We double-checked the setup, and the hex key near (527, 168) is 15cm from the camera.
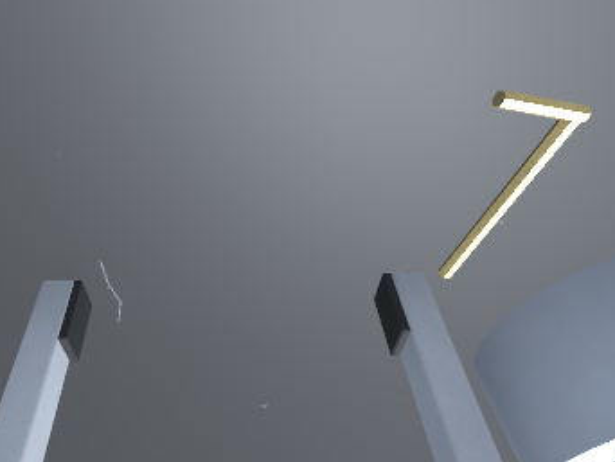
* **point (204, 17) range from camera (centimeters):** 10.2
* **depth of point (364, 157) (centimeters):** 13.9
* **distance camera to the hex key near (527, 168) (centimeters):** 15
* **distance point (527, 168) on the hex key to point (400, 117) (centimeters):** 4.5
